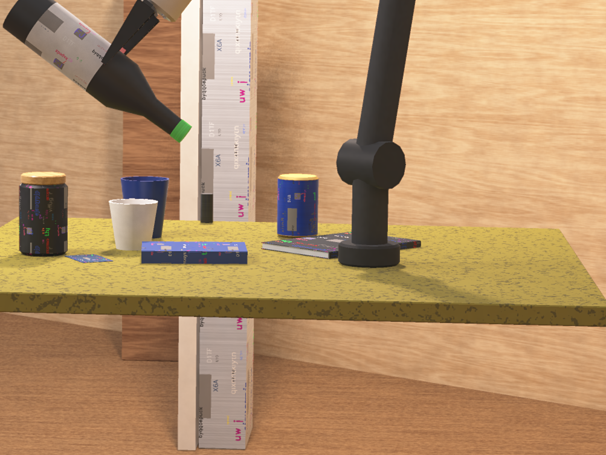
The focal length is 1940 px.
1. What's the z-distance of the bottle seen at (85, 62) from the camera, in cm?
about 274 cm
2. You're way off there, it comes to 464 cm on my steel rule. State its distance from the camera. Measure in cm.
464 cm
